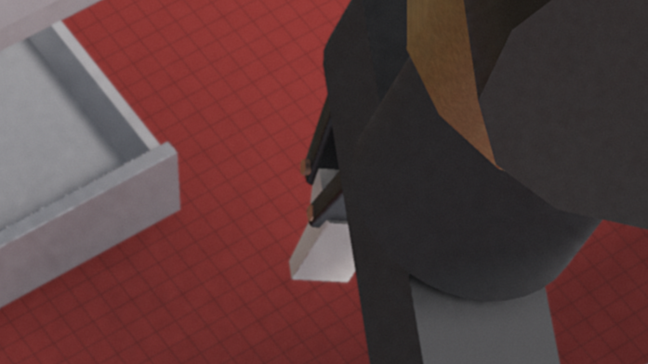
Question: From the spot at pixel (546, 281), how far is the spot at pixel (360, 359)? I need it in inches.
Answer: 51.9 inches or so.

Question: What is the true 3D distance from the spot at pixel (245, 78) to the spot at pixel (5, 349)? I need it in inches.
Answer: Around 11.4 inches.

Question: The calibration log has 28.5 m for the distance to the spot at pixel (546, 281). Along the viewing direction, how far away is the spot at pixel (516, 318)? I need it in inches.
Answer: Around 28.5 inches.

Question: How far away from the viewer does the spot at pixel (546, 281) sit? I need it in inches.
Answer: It looks closer to 28.5 inches, so I'd double-check that 28.5 m.

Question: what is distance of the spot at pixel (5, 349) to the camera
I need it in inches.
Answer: About 80.3 inches.

